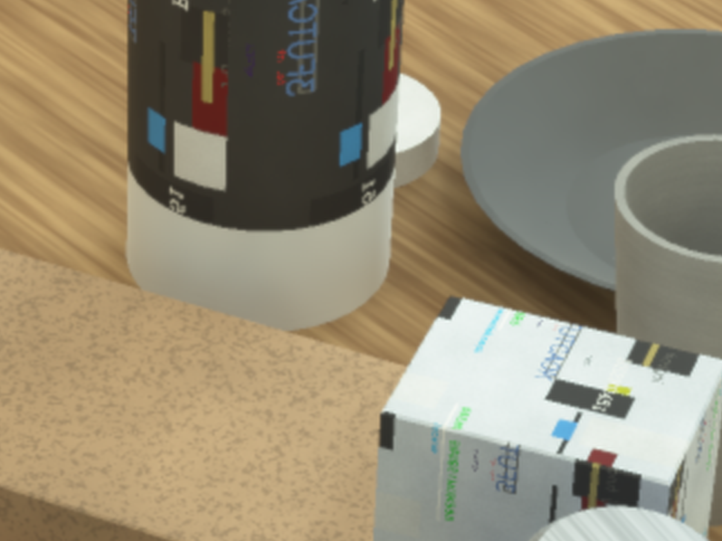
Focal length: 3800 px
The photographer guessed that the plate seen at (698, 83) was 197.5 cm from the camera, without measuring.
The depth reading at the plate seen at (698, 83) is 134.5 cm.
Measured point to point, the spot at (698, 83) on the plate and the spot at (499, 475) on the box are 36.6 cm apart.
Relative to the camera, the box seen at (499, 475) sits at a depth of 100.9 cm.
